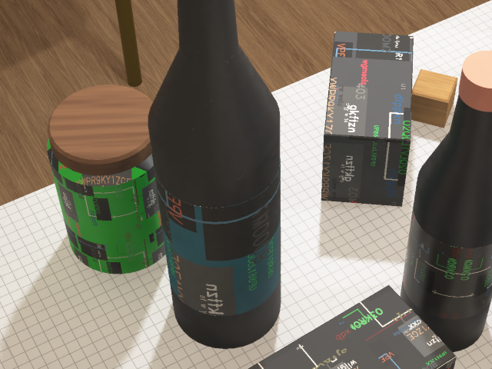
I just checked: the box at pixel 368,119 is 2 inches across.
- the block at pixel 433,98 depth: 26.9 inches
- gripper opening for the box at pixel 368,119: 2 inches
